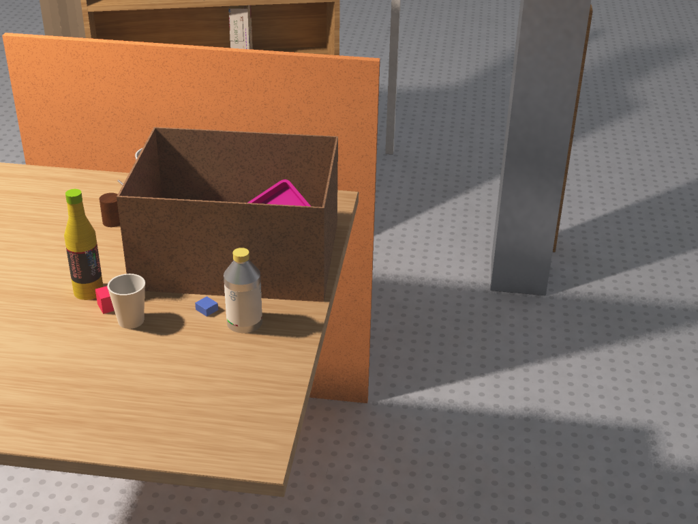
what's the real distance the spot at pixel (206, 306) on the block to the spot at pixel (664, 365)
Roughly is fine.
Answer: 1.9 meters
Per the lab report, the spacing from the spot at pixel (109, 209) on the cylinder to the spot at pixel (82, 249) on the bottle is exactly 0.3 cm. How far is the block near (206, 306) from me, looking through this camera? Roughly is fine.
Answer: 2 meters
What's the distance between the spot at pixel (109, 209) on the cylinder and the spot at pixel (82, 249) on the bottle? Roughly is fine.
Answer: That 0.3 cm doesn't fit this picture. I'd estimate 0.3 meters.
